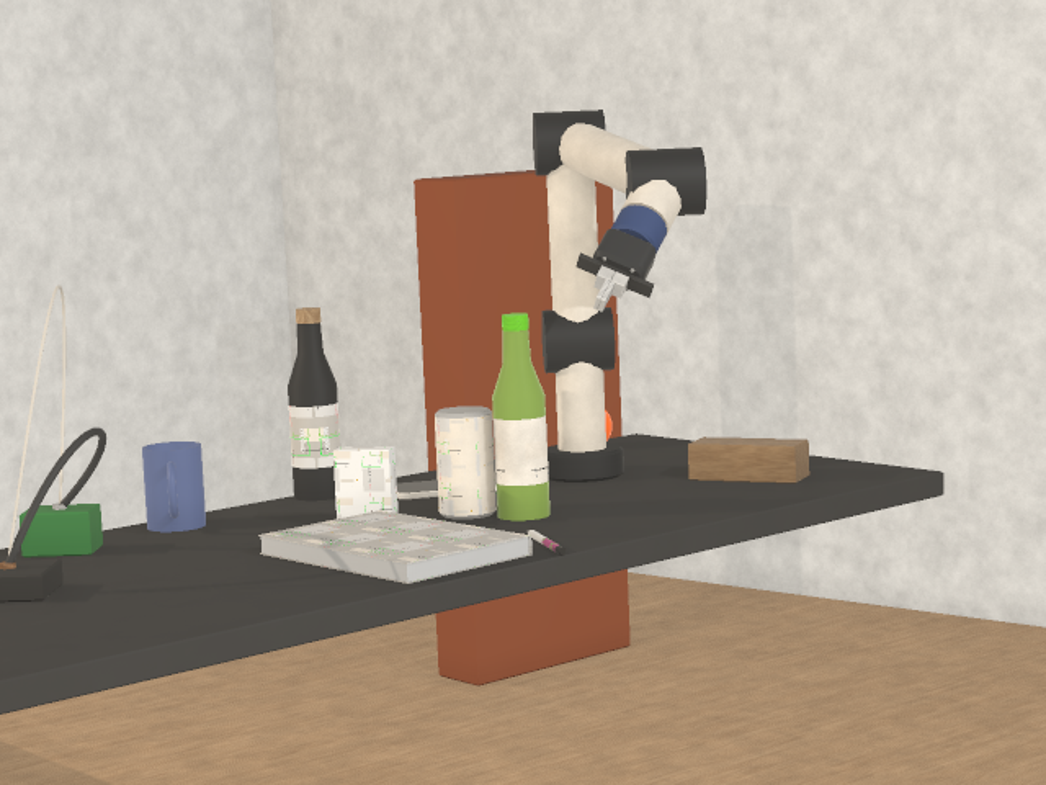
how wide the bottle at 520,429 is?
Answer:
0.06 meters
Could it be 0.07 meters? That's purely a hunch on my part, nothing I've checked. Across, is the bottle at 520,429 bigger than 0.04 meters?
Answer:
yes
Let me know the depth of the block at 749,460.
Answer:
2.78 meters
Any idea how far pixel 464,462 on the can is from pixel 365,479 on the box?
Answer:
0.12 meters
